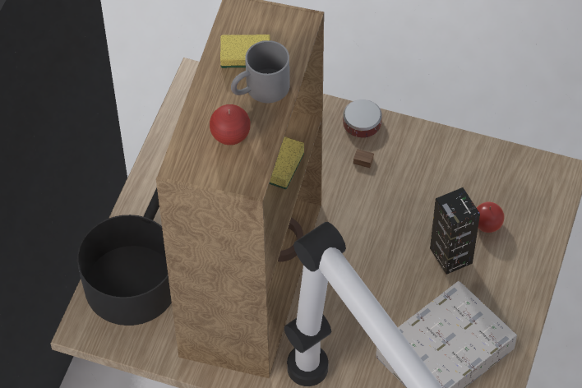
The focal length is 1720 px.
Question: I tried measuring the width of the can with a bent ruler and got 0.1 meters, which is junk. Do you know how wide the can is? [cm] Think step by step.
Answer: Distance from the camera ≈ 376.8 cm
Edge pixels: (343, 118), (381, 118)
Size in the image = 381 - 343 = 38 px
Real size = distance from the camera · size in the image / focal length = 376.8 · 38 / 1720 = 8.3 cm
